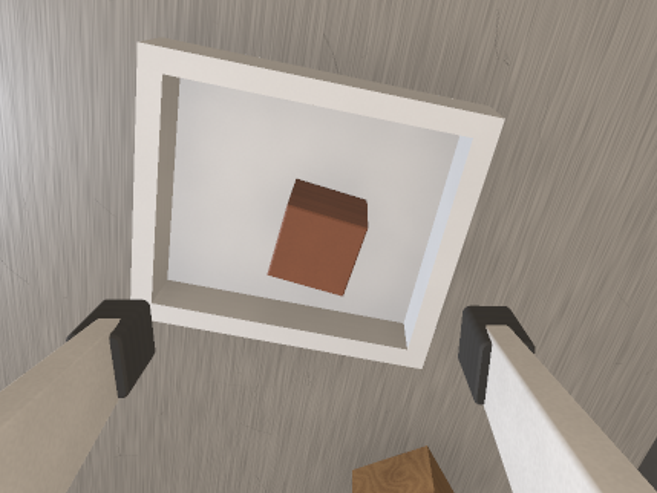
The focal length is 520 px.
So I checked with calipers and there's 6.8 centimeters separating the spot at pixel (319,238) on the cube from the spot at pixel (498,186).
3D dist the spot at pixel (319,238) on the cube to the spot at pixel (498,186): 6.8 centimeters
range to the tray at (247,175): 18 centimeters
